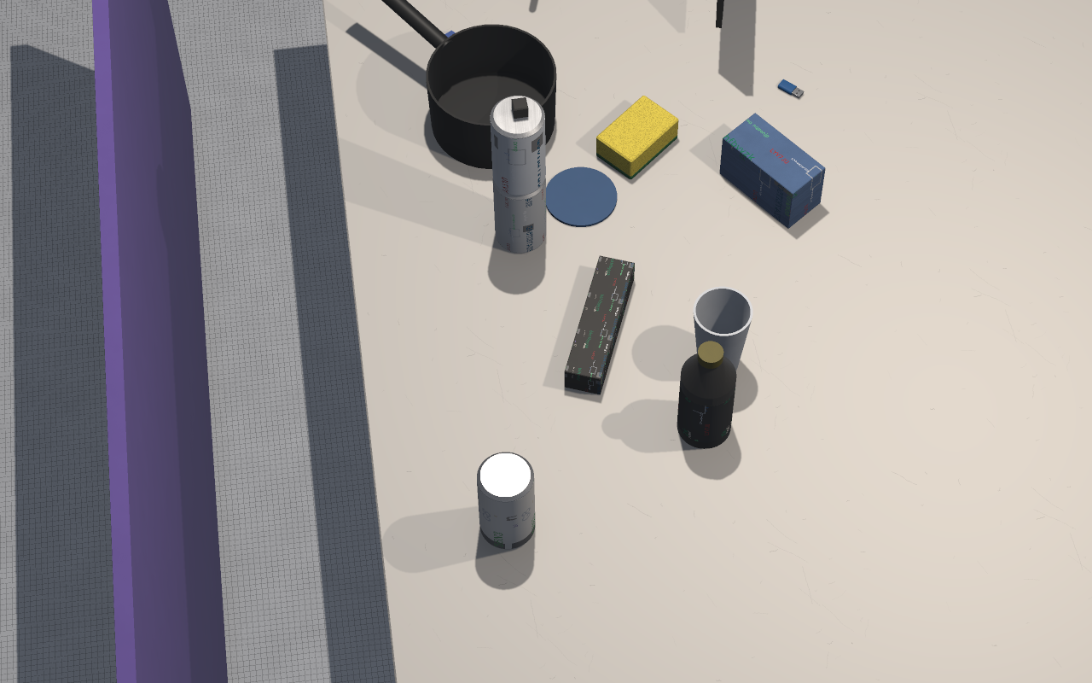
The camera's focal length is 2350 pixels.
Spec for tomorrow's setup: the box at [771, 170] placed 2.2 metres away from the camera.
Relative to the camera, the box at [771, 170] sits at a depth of 3 metres.
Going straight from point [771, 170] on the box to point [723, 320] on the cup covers 0.2 metres.
